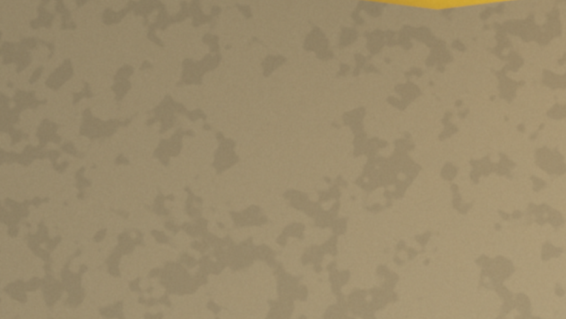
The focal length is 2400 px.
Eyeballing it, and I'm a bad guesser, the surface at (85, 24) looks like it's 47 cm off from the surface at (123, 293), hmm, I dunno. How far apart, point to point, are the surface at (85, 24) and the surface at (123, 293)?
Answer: 3.4 cm
